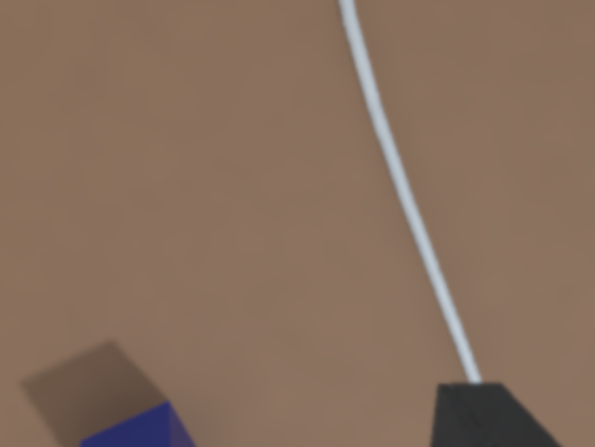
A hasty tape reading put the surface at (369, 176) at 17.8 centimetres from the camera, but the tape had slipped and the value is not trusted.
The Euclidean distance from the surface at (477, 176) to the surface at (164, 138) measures 13.2 centimetres.
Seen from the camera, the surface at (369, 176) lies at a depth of 36.7 centimetres.
